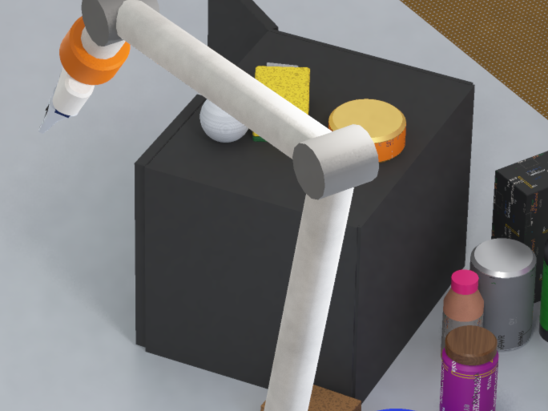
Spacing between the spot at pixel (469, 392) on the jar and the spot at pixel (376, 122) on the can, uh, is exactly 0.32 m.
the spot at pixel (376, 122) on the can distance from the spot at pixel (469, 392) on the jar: 0.32 m
